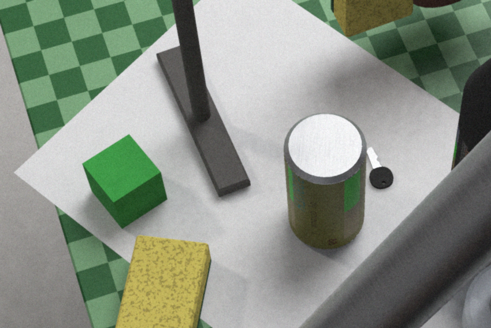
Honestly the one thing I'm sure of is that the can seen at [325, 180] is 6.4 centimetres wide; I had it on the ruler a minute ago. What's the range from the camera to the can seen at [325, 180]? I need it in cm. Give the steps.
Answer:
Physical size = 6.4 cm (your figure)
Edge pixels: (286, 181), (365, 181)
Apparent size = 365 - 286 = 79 px
Focal length: about 1300 px
Depth = focal length * physical size / apparent size = 1300 * 6.4 / 79 = 105.3 cm
